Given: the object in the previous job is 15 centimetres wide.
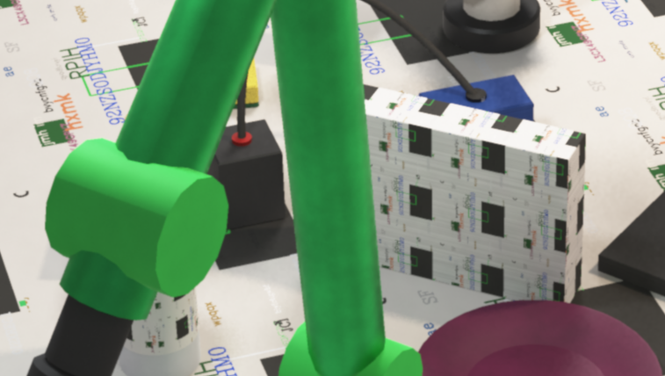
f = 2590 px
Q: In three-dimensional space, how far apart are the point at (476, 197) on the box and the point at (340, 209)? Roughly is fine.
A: About 52 centimetres
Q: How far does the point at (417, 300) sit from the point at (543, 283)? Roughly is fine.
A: About 14 centimetres
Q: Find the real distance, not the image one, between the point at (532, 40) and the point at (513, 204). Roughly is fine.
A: About 55 centimetres
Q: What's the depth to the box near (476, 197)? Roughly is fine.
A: About 279 centimetres
